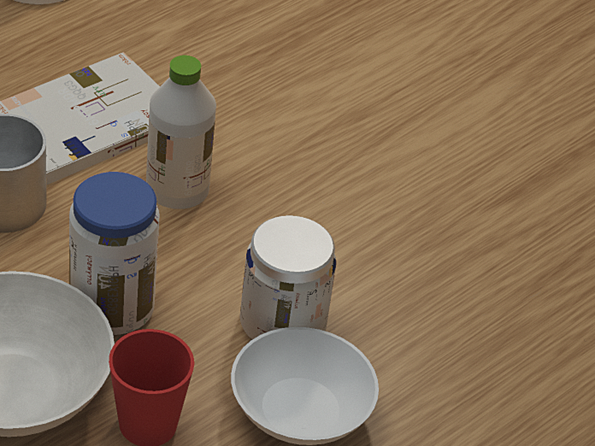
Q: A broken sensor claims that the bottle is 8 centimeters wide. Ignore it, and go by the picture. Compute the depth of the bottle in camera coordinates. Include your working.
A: True span ~ 6.2 cm
Endpoints: (149, 130), (213, 134)
Span in pixels = sqrt((213 - 149)**2 + (134 - 130)**2) = 64 px
Focal length ~ 1710 px
Depth = focal length * true span / span in pixels = 1710 * 6.2 / 64 = 165.7 cm
